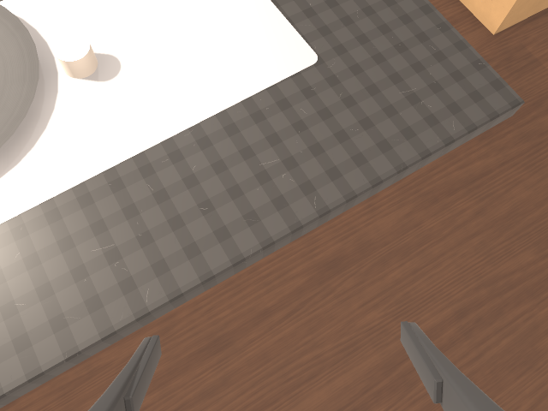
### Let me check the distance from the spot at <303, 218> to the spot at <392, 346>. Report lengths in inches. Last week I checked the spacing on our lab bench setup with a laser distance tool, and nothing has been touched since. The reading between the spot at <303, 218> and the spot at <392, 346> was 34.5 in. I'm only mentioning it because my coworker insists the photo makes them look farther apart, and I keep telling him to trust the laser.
34.5

